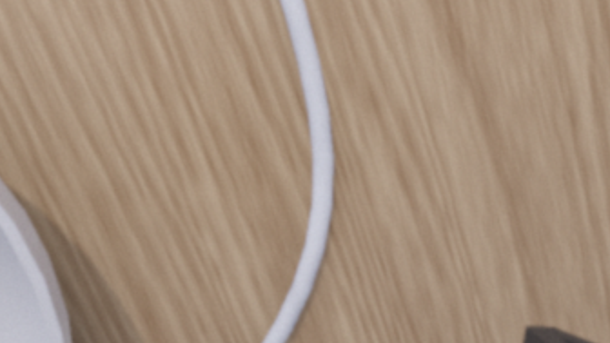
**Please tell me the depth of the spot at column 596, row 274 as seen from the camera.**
Close to 19.3 cm.

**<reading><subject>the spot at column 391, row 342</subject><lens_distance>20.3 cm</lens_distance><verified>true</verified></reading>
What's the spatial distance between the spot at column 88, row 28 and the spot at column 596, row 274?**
18.8 cm

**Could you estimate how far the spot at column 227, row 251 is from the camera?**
It's 19 cm away.

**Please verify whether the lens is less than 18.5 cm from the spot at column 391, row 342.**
Nope

